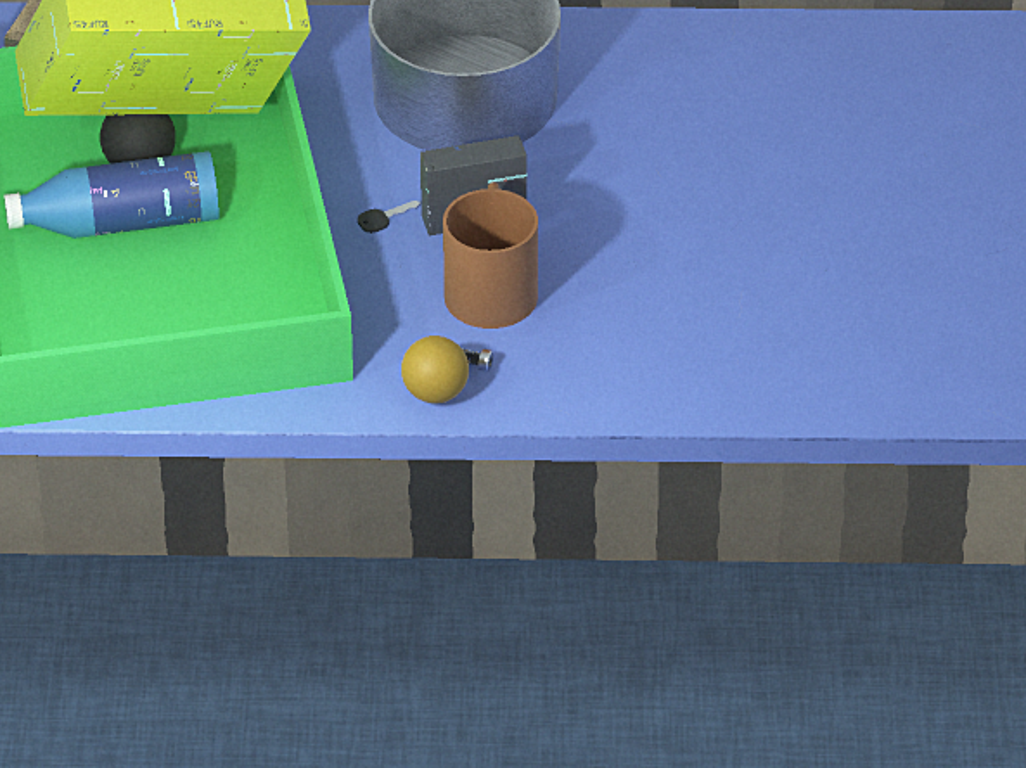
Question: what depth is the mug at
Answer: about 13.5ft

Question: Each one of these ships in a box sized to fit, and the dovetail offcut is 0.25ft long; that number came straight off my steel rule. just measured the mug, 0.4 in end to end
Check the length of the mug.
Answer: That 0.4 in doesn't fit this picture. I'd estimate 0.4ft.

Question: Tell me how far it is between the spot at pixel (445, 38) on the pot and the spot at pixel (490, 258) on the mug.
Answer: about 1.3ft

